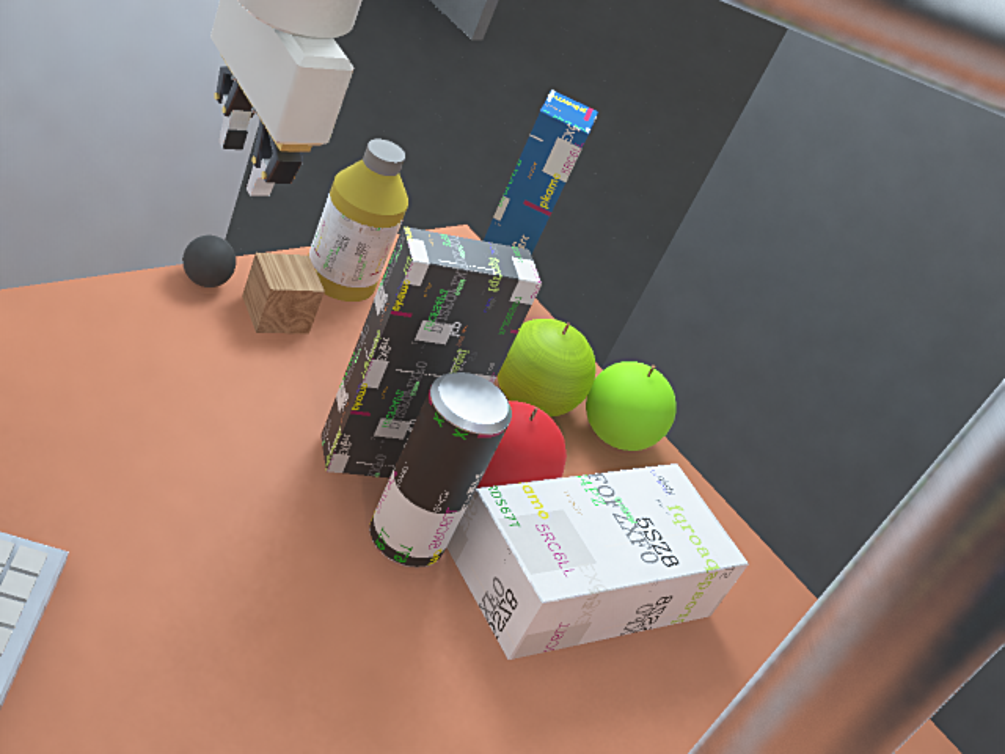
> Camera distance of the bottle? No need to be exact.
100 cm.
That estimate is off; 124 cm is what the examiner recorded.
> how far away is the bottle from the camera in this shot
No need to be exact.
It's 124 cm away.
